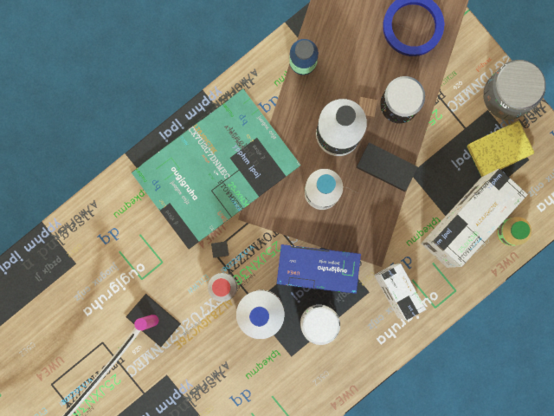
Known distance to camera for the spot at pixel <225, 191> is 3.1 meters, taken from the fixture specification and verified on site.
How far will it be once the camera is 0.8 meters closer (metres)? That would be 2.3 meters.
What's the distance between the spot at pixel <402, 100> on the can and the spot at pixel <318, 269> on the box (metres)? Straight line: 0.4 meters.
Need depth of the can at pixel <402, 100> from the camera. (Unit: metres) 3 meters.
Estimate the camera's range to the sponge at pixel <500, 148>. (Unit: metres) It's 3.1 meters away.
